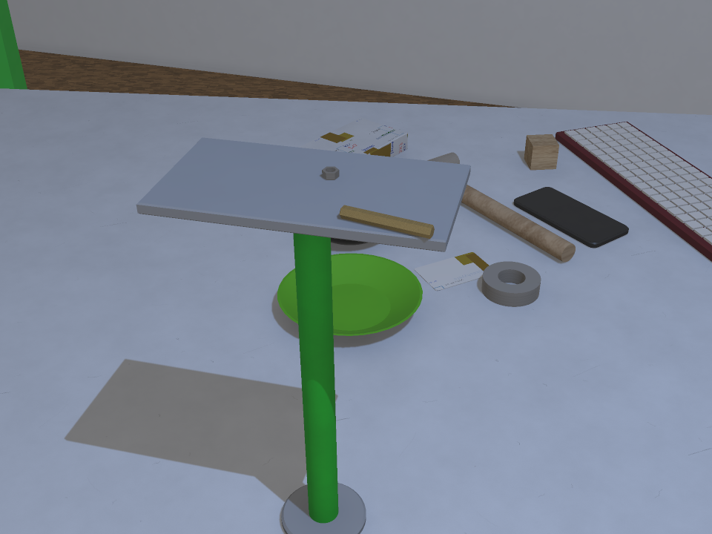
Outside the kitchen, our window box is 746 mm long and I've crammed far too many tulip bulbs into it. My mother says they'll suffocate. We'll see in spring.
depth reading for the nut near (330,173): 545 mm
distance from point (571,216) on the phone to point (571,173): 149 mm
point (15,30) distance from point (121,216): 3420 mm
